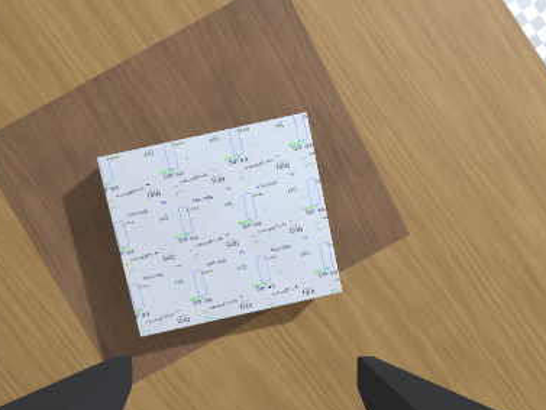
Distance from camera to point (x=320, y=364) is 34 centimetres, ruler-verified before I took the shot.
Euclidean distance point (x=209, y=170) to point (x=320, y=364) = 16 centimetres
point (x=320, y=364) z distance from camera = 34 centimetres
